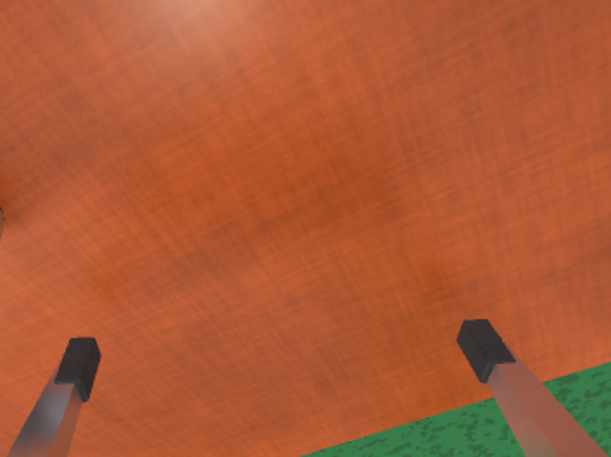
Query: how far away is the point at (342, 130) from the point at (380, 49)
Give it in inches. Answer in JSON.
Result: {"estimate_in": 0.7}
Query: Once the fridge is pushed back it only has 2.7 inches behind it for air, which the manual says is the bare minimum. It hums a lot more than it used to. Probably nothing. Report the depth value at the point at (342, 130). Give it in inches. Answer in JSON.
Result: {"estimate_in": 3.8}
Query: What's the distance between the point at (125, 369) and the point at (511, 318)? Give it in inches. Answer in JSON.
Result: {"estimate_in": 4.5}
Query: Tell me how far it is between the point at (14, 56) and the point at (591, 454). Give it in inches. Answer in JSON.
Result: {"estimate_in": 5.3}
